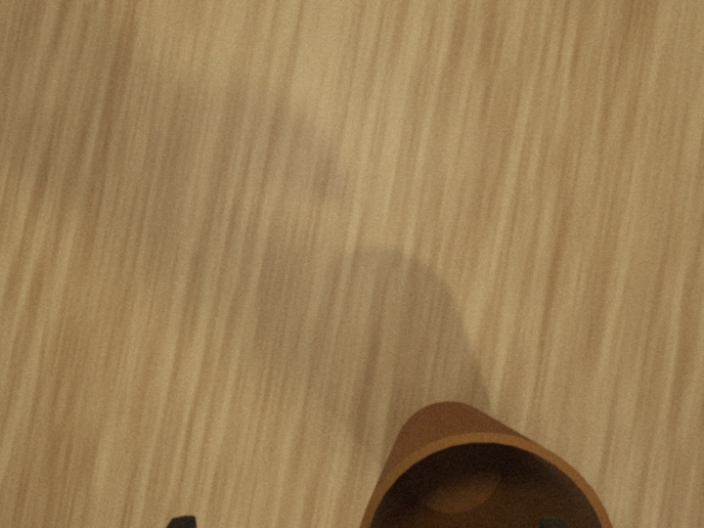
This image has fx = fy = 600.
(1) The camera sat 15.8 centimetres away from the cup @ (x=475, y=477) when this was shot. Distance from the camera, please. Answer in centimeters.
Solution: 15.8 cm
